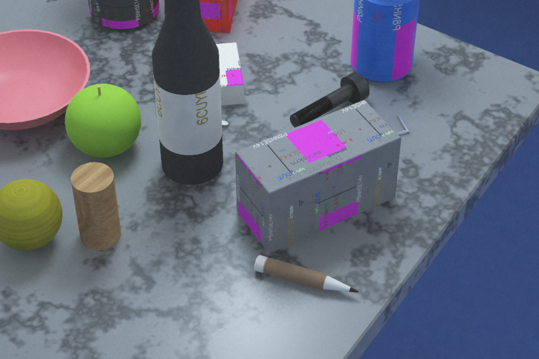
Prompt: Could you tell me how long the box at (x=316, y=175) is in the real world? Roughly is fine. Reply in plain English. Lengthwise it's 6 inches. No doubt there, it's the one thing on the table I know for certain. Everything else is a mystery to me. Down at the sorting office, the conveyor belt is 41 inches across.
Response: Along its longest axis, the box at (x=316, y=175) measures 6 inches.

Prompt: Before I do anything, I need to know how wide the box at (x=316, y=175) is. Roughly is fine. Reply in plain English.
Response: The width of the box at (x=316, y=175) is 4 inches.

